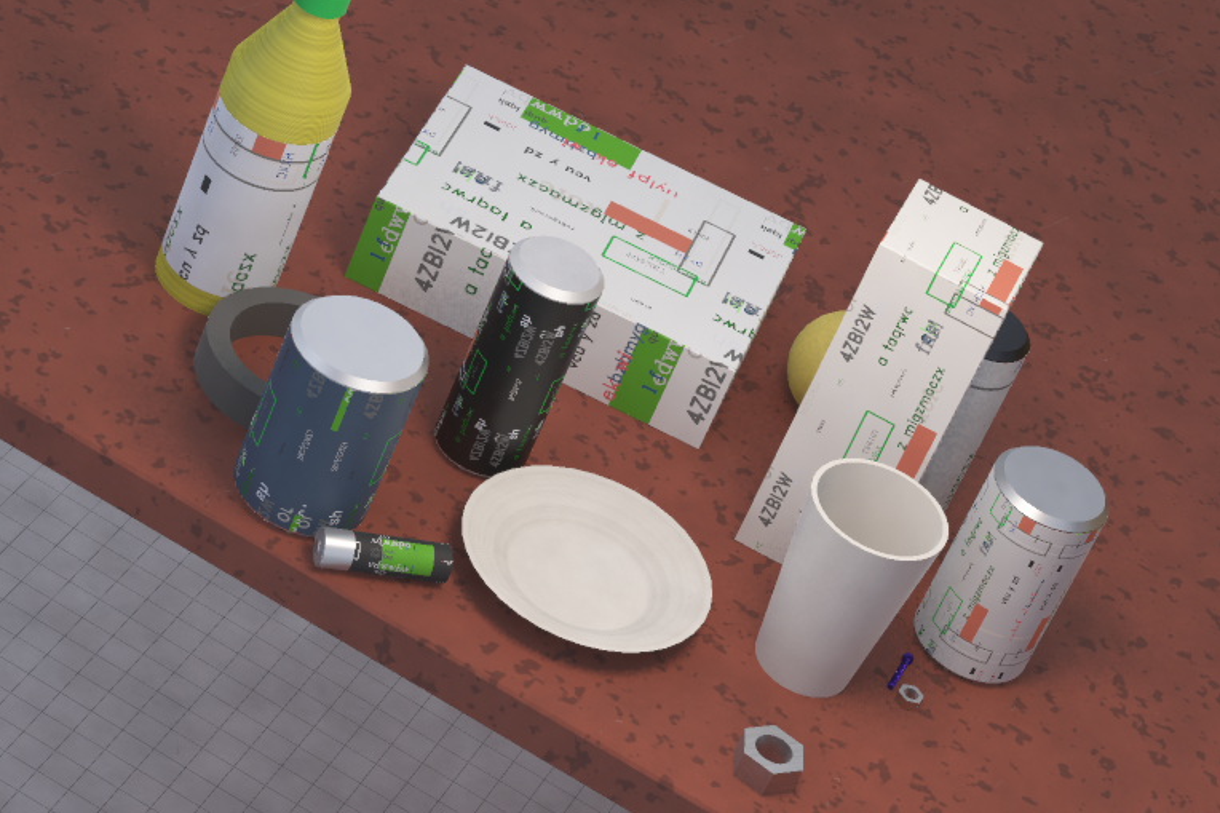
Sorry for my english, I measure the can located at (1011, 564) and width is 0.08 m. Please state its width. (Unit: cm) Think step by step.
Actual size ≈ 8.0 cm (from the question)
No estimate is needed, so the answer is 8.0 cm.
